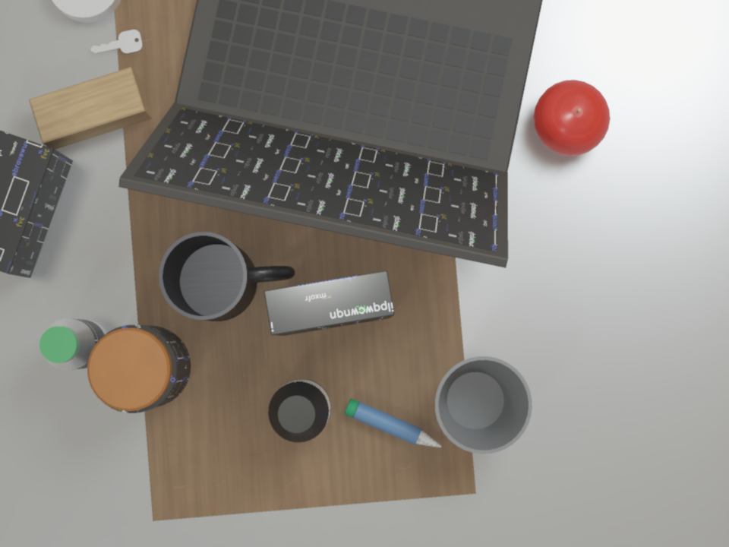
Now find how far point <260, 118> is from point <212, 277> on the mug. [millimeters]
Around 147 mm.
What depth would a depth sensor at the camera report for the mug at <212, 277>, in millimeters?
Its depth is about 1178 mm.
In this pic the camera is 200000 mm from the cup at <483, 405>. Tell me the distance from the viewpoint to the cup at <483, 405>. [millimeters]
Roughly 1174 mm. The 200000 mm figure must have the wrong number or unit.
